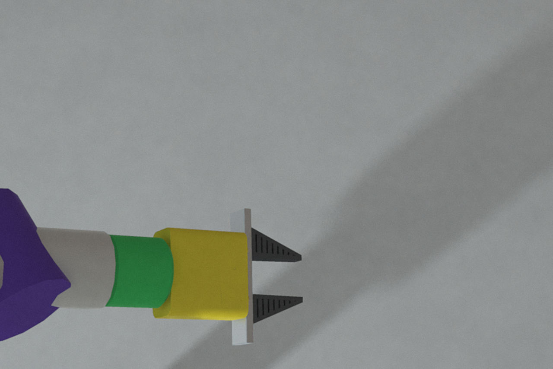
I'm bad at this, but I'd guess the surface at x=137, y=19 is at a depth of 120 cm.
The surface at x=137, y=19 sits 119.8 cm from the camera.
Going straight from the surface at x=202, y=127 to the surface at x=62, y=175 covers 14.9 cm.
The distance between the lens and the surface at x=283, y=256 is 80.9 cm.
